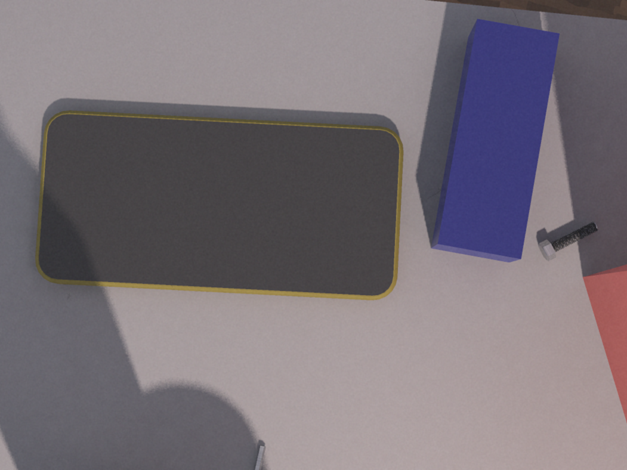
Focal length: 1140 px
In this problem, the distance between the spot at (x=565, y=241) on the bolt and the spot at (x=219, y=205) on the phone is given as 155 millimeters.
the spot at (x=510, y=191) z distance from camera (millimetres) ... 481
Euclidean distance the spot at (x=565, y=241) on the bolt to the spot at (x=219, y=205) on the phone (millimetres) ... 155
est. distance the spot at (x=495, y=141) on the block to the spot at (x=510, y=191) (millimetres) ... 22
